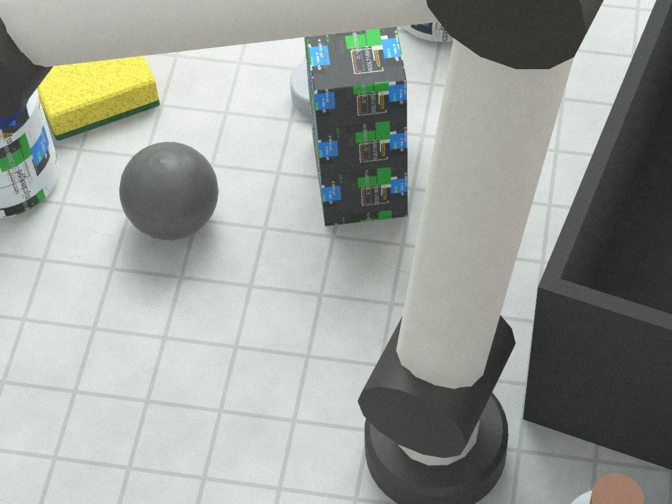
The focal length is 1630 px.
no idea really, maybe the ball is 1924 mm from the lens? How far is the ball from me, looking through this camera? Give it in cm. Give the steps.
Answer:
Physical size ≈ 7.1 cm
Edge pixels: (129, 161), (207, 220)
Size in pixels = √((207 - 129)² + (220 - 161)²) = 98 px
Depth = focal length × physical size / size in pixels = 1630 × 7.1 / 98 = 118.1 cm
